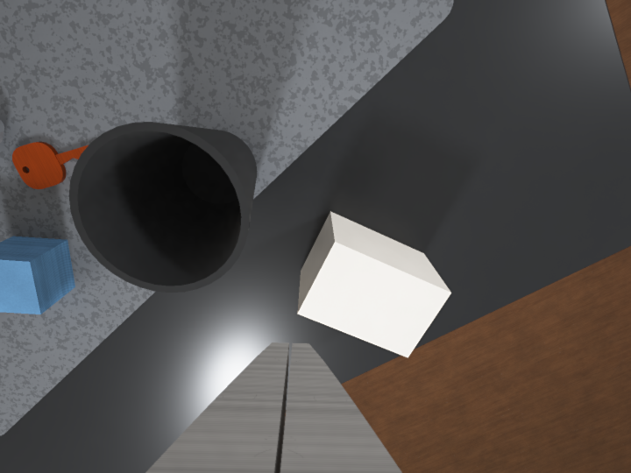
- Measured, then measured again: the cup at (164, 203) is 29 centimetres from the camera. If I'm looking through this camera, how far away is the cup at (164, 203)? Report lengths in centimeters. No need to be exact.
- 29 centimetres.
